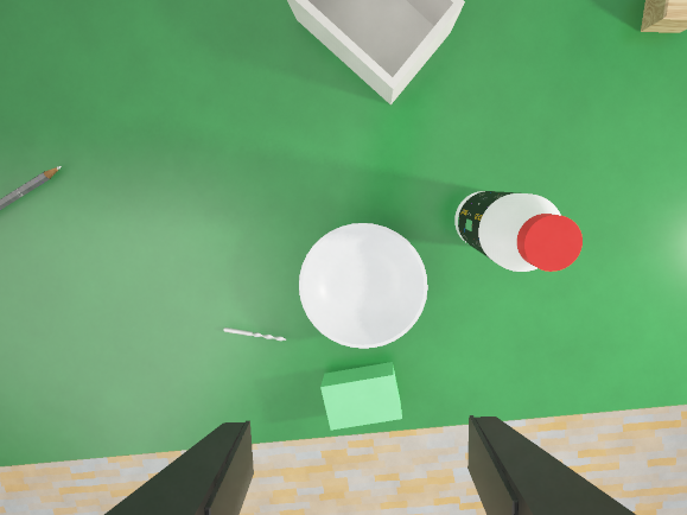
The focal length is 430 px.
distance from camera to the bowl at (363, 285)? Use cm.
39 cm
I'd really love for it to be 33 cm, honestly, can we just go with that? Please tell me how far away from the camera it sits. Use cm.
39 cm
